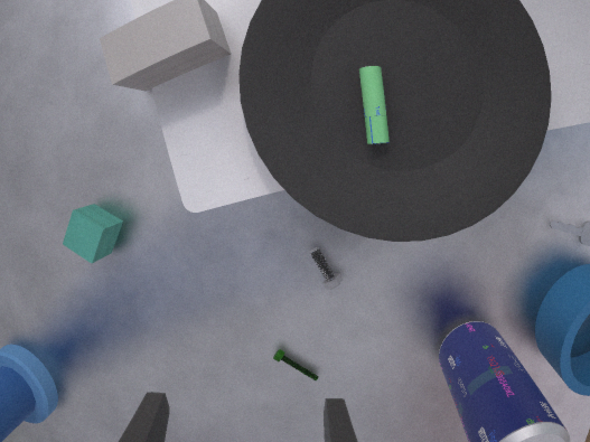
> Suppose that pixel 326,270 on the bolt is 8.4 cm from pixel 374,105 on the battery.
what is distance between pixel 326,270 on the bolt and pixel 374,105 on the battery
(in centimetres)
8.4
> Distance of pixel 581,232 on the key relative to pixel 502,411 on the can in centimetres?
11.9
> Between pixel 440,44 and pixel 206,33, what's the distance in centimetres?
11
